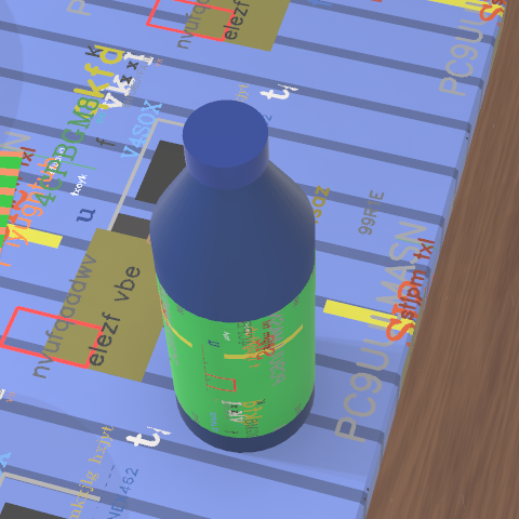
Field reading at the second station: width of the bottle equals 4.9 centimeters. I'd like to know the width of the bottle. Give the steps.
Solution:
Physical span ≈ 4.9 cm (given)
No estimate is needed, so the answer is 4.9 cm.
